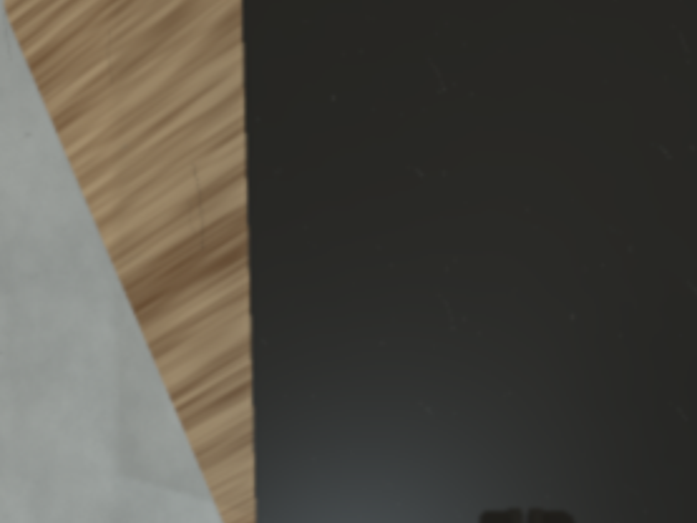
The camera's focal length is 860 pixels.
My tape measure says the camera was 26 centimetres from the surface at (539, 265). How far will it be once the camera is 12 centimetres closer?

14 centimetres

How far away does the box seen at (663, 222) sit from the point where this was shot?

24.6 centimetres

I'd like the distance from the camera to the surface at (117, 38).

38 centimetres

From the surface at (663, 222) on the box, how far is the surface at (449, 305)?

7 centimetres

